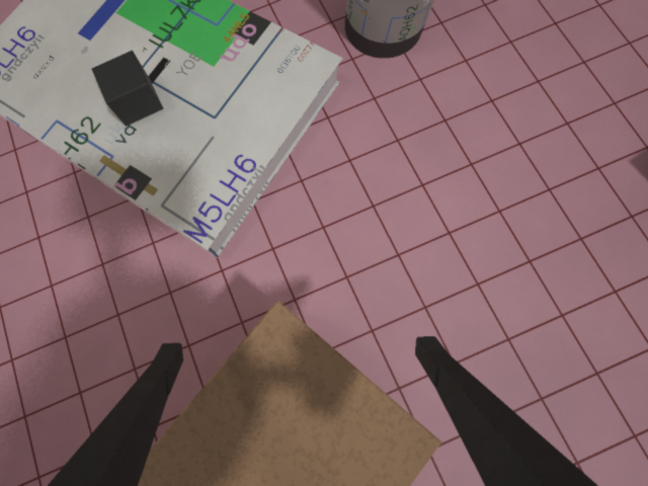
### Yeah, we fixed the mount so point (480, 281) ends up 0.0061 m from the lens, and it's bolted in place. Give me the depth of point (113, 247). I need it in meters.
0.243 m

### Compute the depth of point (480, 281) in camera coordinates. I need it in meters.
About 0.248 m, going by the photo. Is 0.0061 m a typo?

